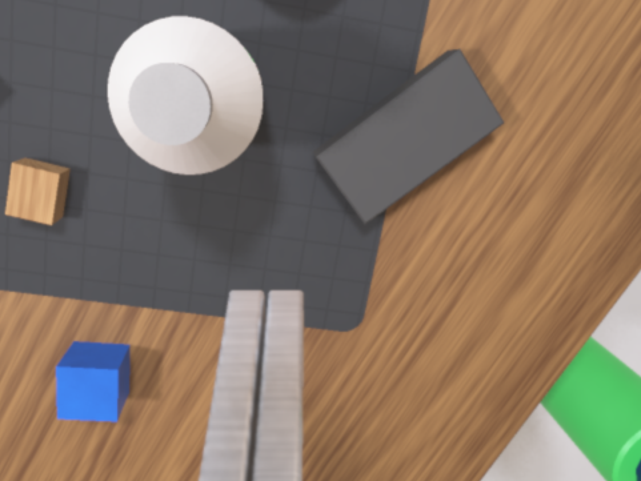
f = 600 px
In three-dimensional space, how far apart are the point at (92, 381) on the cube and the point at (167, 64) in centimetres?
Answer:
Approximately 25.8 cm.
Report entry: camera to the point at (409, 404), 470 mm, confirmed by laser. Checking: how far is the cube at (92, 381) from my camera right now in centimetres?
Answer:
Approximately 39.7 cm.
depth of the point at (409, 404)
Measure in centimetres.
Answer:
47 cm.
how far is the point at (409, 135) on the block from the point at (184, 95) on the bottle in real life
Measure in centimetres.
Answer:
Approximately 19.1 cm.
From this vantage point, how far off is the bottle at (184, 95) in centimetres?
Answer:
Approximately 22.4 cm.
